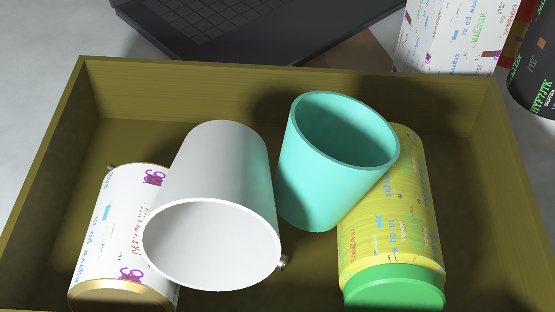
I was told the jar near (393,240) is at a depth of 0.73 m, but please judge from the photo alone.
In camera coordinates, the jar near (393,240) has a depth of 0.406 m.
